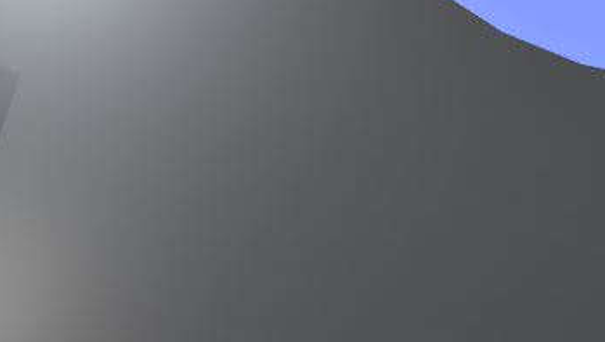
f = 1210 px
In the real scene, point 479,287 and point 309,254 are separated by 29 millimetres, point to point.
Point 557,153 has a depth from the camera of 193 millimetres.
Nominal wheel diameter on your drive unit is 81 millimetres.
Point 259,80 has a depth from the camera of 185 millimetres.
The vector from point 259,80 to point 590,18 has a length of 49 millimetres.
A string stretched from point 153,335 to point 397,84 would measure 60 millimetres.
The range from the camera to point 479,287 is 203 millimetres.
